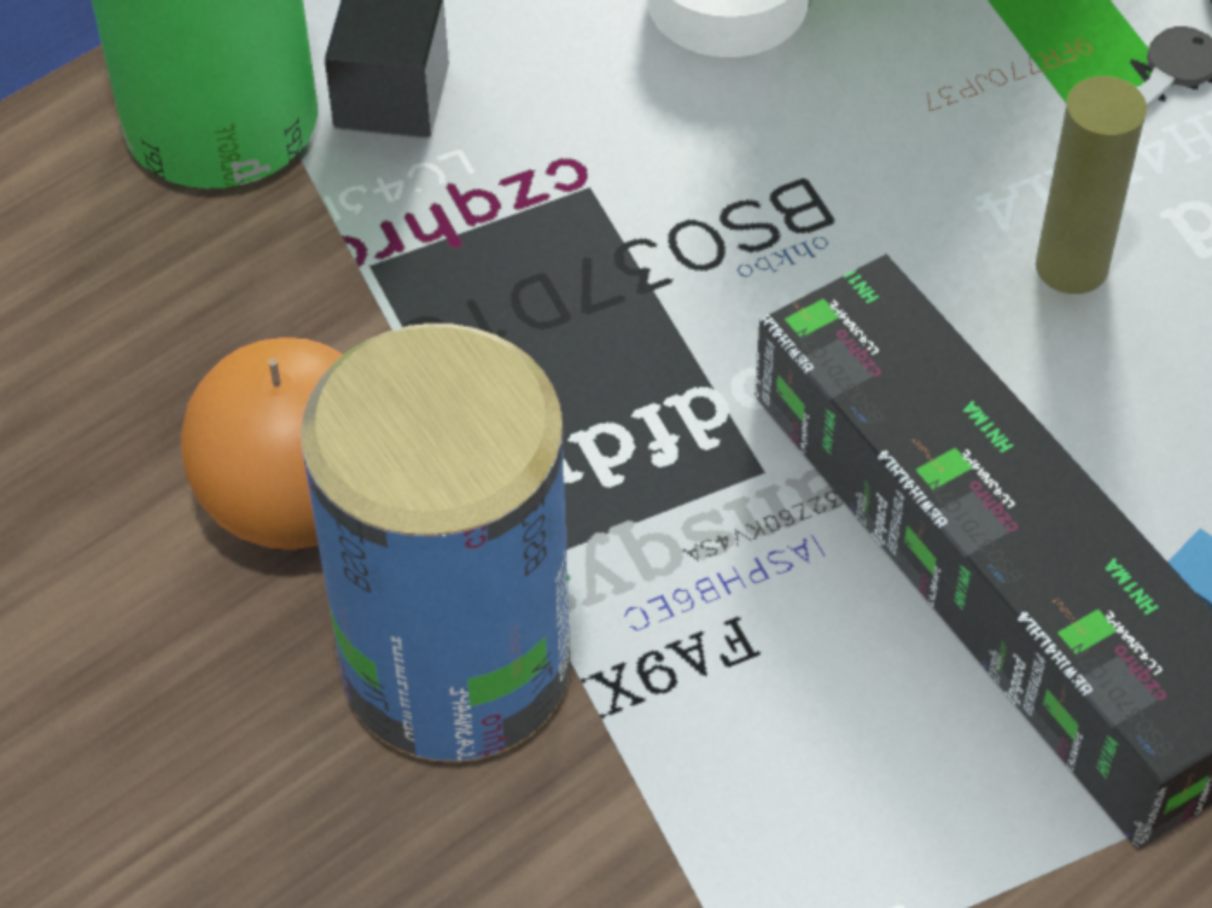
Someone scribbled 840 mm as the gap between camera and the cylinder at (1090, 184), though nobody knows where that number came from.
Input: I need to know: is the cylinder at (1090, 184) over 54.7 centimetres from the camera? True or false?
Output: true
